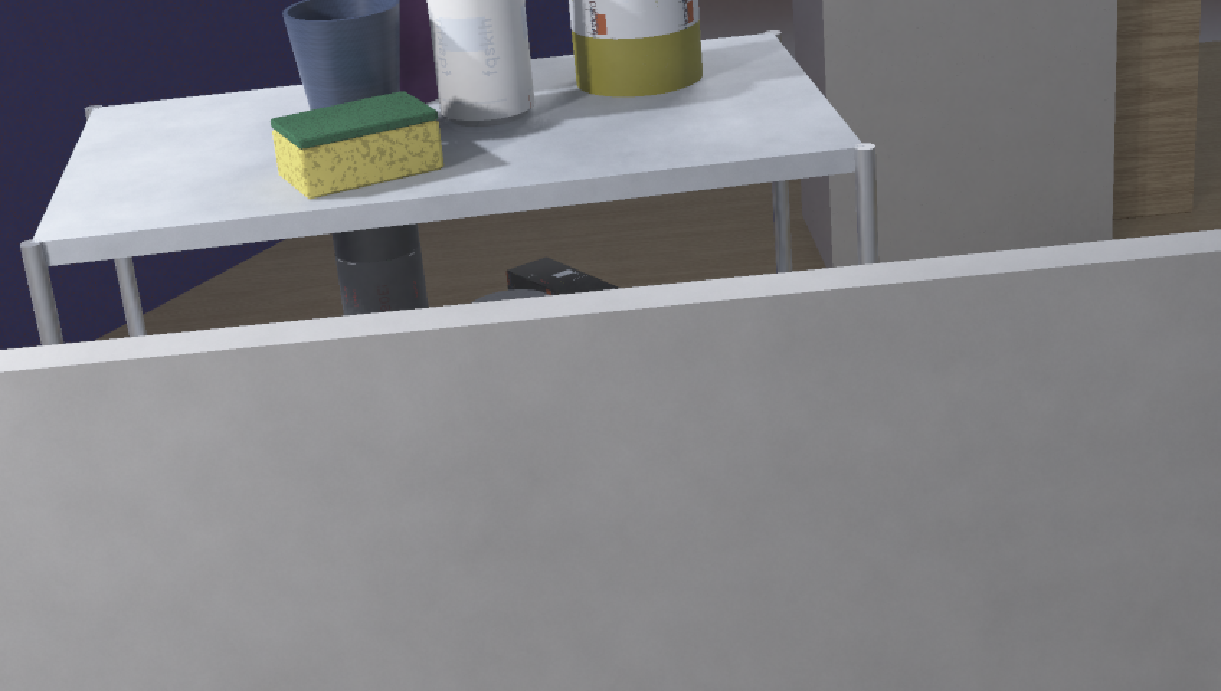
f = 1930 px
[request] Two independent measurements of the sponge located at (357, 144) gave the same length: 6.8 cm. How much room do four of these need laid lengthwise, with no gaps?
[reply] It works out to 27.2 cm.
